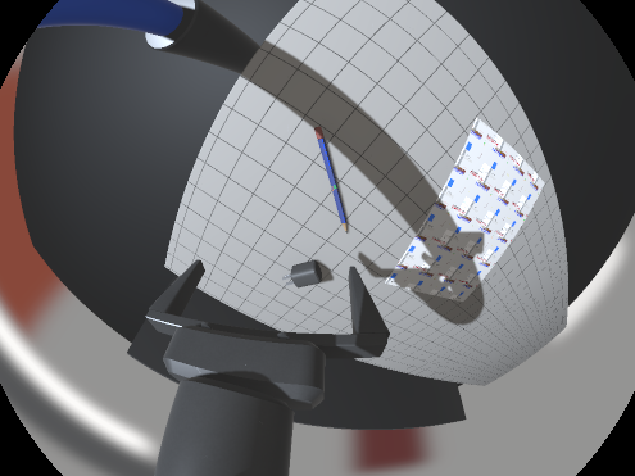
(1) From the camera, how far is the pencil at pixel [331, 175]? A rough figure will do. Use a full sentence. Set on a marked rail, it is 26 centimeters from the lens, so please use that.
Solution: The range from the camera to the pencil at pixel [331, 175] is 26 centimeters.
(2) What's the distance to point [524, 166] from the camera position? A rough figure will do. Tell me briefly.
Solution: The camera depth at point [524, 166] is 23 centimeters.
